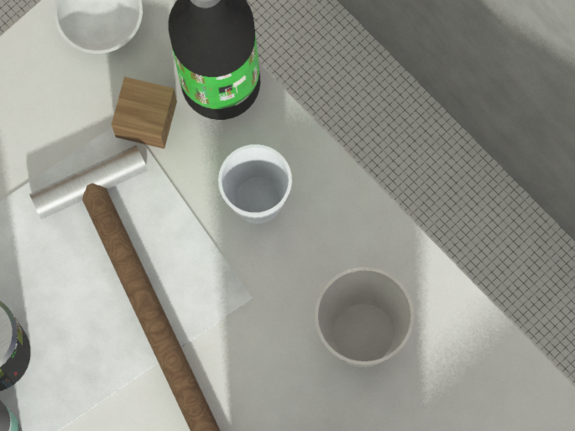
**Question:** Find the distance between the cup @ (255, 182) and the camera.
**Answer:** Roughly 2.41 metres

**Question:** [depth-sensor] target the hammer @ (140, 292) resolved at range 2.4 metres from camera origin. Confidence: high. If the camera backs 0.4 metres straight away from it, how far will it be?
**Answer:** 2.8 metres

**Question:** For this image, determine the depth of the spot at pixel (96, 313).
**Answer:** Roughly 2.42 metres

